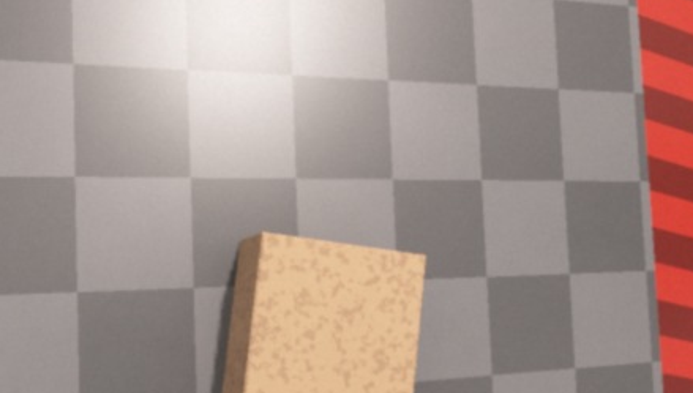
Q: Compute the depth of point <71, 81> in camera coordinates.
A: Around 19.8 centimetres.
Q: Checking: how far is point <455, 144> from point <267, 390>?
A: Estimated: 14.3 centimetres.
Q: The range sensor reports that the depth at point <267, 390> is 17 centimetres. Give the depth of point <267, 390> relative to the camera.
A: The camera is 17 centimetres from point <267, 390>.
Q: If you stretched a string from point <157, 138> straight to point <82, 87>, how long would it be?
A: I get 3.4 centimetres.
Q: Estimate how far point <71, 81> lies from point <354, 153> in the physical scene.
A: It comes to 11.9 centimetres.
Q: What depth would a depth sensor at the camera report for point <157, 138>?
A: Depth: 20.9 centimetres.
